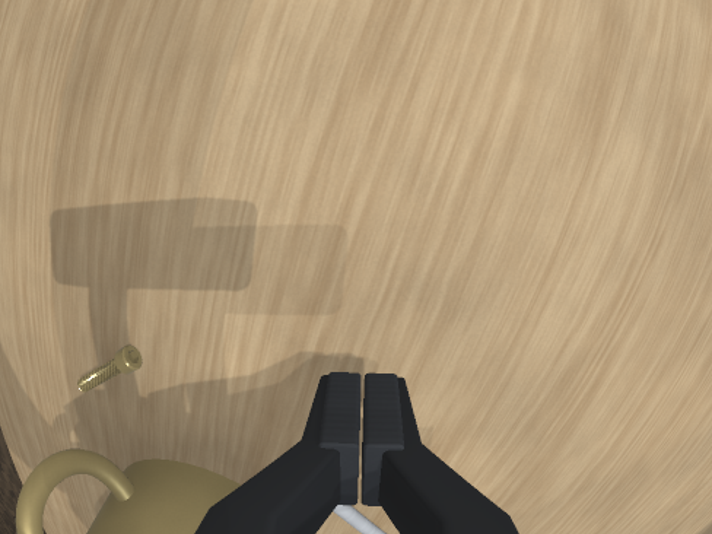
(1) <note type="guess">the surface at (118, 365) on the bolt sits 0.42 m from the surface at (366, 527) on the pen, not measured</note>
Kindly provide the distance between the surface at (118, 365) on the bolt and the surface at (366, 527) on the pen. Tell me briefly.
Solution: That's roughly 0.12 m.
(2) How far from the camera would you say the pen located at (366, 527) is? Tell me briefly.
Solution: The pen located at (366, 527) sits about 0.141 m away.
